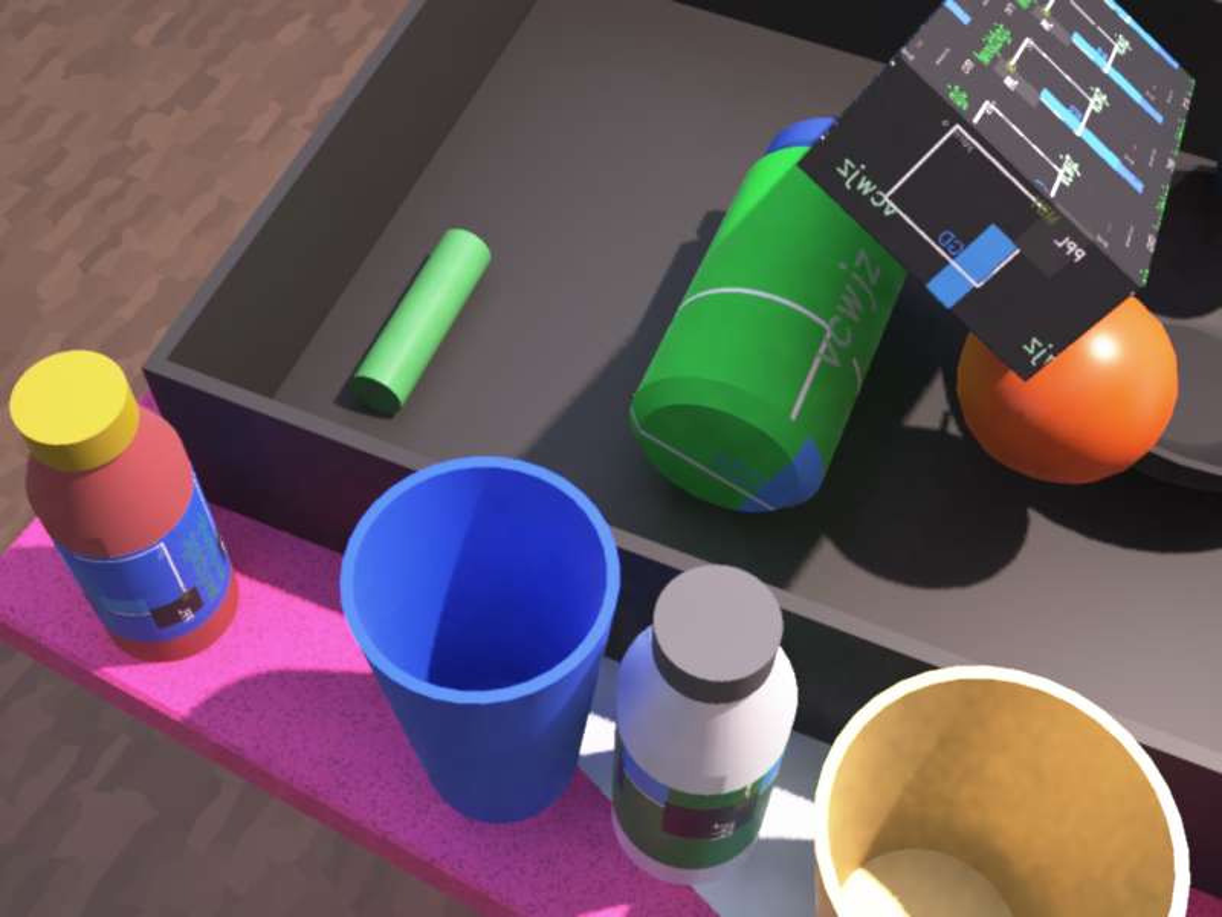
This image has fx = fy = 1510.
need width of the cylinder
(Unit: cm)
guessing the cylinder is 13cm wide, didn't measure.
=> 1.8
